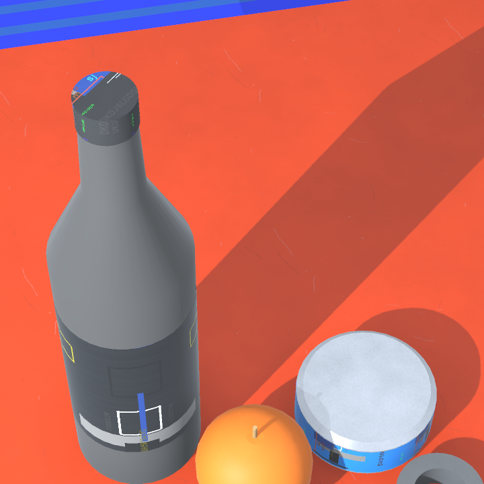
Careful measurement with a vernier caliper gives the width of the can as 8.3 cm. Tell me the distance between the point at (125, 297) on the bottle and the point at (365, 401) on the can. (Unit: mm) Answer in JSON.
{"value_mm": 208}
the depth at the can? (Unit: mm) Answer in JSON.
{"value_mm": 851}
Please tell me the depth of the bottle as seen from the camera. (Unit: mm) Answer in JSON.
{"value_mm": 704}
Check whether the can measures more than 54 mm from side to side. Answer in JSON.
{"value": true}
